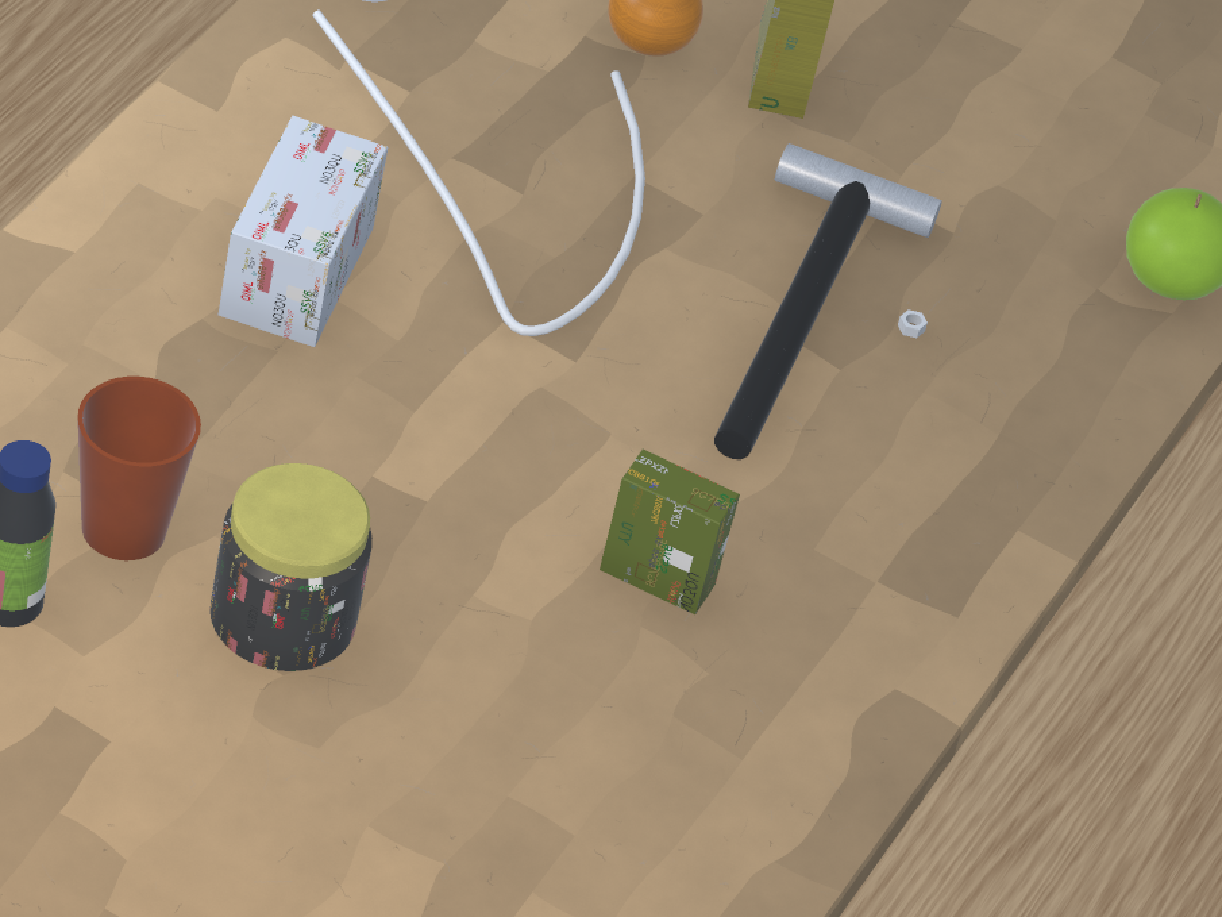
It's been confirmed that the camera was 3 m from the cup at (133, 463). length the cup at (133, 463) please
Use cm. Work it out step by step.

Distance ~ 300.0 cm (from the question)
Edge pixels: (139, 377), (139, 558)
Apparent size = 558 - 377 = 181 px
Focal length ~ 5030 px
Physical size = distance * apparent size / focal length = 300.0 * 181 / 5030 = 10.8 cm
